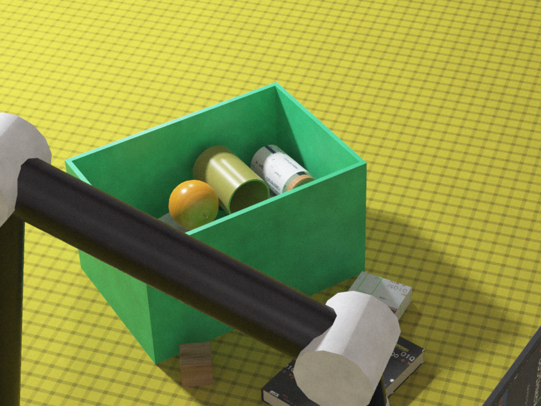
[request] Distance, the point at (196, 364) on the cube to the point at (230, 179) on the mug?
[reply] 0.31 m
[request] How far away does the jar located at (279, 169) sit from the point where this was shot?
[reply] 2.25 m
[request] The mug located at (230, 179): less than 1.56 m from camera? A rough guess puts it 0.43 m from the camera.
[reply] No
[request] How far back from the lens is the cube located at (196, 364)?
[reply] 2.05 m
